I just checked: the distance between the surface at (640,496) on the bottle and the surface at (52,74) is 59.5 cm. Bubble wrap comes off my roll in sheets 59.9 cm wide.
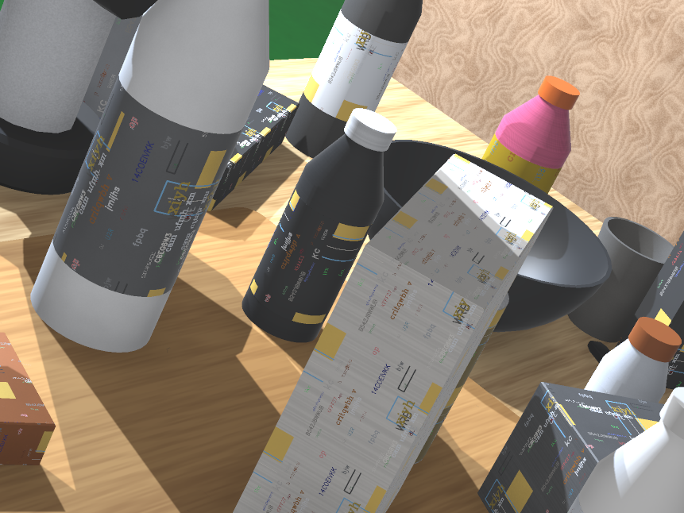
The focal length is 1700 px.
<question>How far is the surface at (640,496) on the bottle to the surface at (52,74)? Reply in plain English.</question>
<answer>The straight-line distance between the surface at (640,496) on the bottle and the surface at (52,74) is 59.5 cm.</answer>
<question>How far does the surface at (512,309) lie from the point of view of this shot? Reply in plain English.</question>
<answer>The camera sees the surface at (512,309) at a depth of 139.4 cm.</answer>
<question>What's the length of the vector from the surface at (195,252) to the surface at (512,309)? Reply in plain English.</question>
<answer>The segment joining the surface at (195,252) and the surface at (512,309) has a length of 26.4 cm.</answer>
